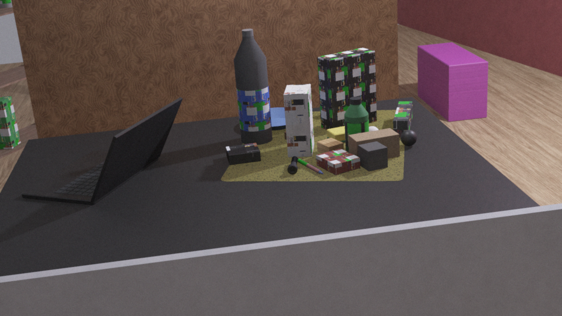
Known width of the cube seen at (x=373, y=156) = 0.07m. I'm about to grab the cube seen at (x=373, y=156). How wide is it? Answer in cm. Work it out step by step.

Actual size = 7.0 cm (your figure)
There's nothing to calculate: the width is 7.0 cm.
